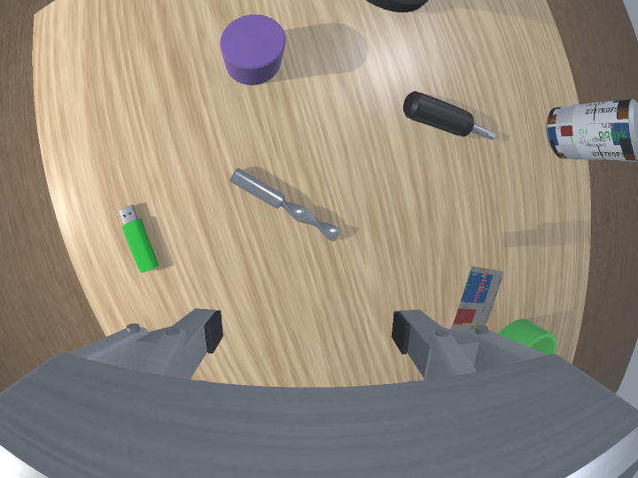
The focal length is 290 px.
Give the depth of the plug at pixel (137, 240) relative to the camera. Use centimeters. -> ~19.2 cm.
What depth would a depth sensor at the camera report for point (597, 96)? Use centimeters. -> ~123.9 cm.
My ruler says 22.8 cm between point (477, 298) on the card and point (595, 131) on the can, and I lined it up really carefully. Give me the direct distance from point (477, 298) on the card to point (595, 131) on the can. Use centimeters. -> 22.8 cm.
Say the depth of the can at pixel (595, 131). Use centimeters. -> ~19.3 cm.
